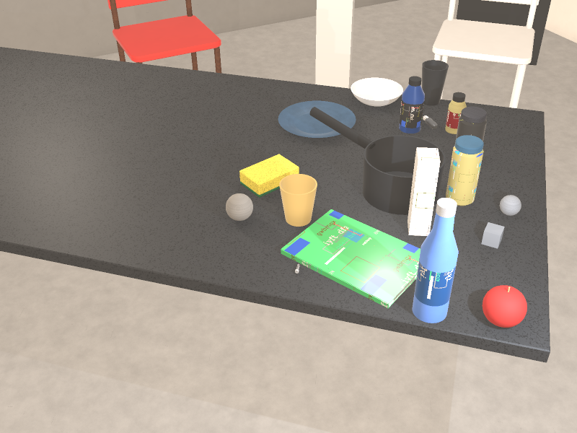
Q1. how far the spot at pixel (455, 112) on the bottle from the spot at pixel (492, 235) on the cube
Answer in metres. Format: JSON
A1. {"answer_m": 0.45}

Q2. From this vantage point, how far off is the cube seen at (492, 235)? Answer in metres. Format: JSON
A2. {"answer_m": 1.27}

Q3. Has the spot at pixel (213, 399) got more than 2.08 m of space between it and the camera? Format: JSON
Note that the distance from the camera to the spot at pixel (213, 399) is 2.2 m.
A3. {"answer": true}

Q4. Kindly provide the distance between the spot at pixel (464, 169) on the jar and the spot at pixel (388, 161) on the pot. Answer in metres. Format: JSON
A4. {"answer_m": 0.22}

